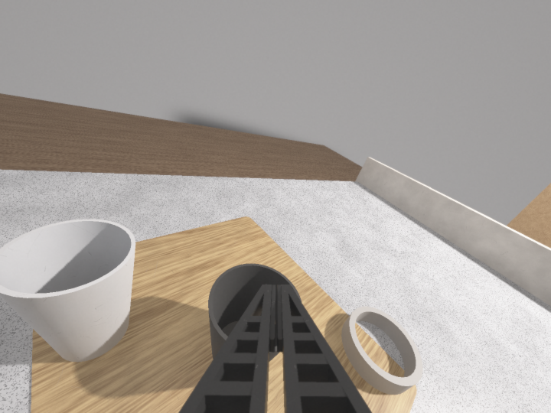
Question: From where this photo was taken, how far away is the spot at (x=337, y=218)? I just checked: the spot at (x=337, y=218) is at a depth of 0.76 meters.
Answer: 0.76 meters

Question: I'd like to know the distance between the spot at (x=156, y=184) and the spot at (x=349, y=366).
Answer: 0.645 meters

